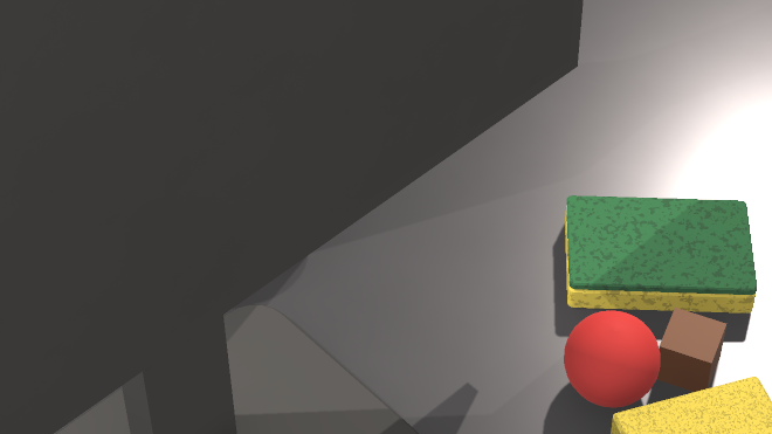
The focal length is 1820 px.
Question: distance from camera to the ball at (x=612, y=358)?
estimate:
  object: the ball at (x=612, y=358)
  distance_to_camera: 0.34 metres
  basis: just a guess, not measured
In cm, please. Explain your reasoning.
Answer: Physical span ≈ 5.5 cm
Edge pixels: (578, 325), (646, 392)
Span in pixels = sqrt((646 - 578)^2 + (392 - 325)^2) = 95 px
Distance = focal length * physical span / span in pixels = 1820 * 5.5 / 95 = 105.4 cm
